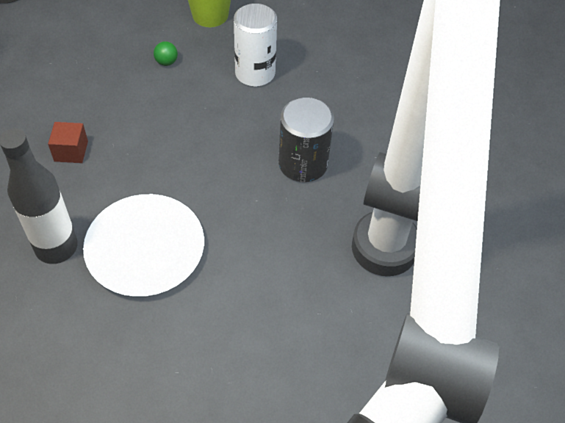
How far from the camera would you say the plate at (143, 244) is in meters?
around 1.03 m
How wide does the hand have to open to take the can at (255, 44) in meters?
around 0.06 m
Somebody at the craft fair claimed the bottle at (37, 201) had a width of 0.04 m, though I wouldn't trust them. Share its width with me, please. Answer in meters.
around 0.06 m
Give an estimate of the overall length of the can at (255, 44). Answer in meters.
around 0.13 m
